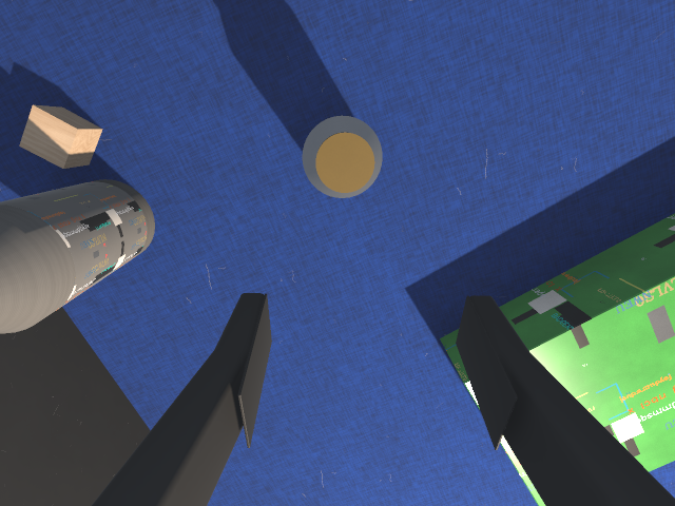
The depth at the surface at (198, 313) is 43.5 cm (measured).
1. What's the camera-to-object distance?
Using the given value, 43.5 cm.
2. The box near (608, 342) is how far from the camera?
36.3 cm.
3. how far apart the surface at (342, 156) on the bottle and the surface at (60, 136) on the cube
26.5 cm
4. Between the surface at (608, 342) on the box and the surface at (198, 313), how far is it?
It comes to 42.1 cm.
